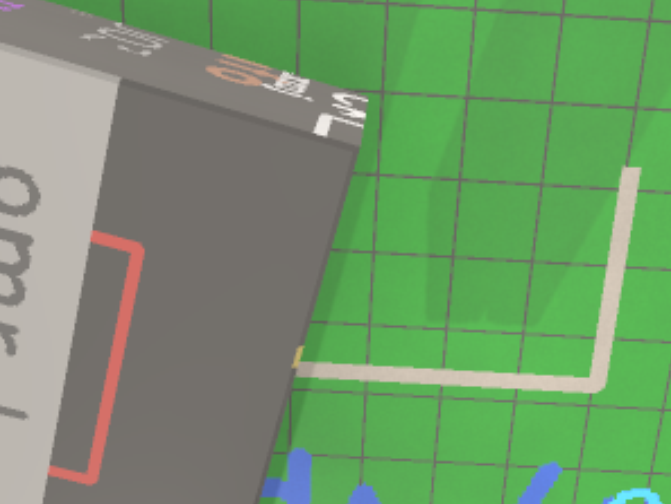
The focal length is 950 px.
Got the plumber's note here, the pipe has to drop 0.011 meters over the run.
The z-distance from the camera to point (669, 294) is 0.17 meters.
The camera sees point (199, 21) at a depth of 0.16 meters.
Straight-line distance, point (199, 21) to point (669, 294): 0.1 meters.
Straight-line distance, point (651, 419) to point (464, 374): 0.04 meters.
